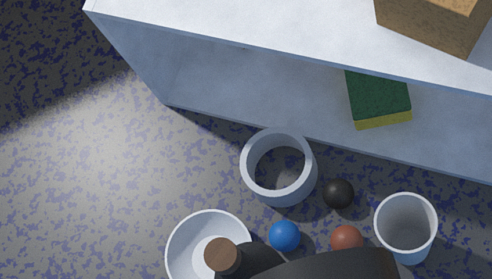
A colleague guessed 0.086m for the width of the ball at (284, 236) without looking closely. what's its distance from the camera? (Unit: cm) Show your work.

Real size ≈ 3.8 cm
Opposite edges: (268, 235), (300, 235)
Size in pixels = 300 − 268 = 32 px
Focal length ≈ 750 px
Depth = focal length × real size / size in pixels = 750 × 3.8 / 32 = 89.1 cm
